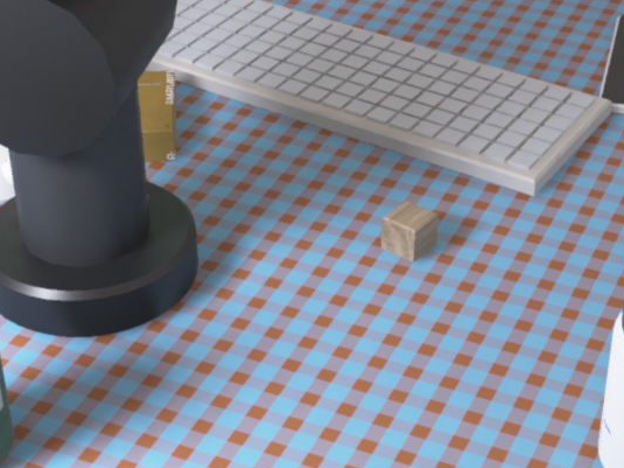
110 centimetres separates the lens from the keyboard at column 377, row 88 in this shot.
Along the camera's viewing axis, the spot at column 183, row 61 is 114.1 centimetres out.
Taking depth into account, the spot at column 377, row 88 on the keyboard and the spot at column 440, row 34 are 13 centimetres apart.
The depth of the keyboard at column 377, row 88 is 110 centimetres.
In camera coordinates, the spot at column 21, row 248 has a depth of 90.9 centimetres.
